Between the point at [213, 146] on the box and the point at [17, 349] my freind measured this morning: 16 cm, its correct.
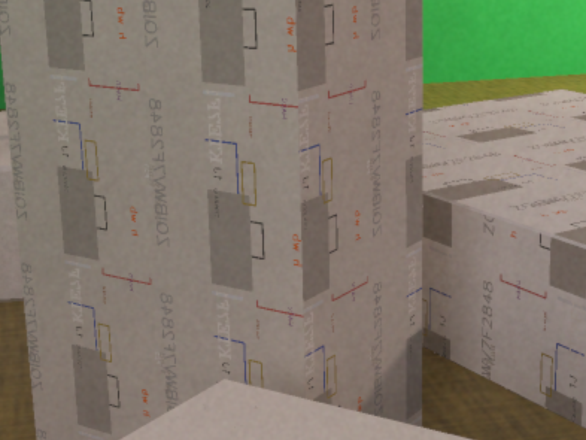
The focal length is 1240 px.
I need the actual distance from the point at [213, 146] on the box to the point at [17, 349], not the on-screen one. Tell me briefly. I get 16 cm.
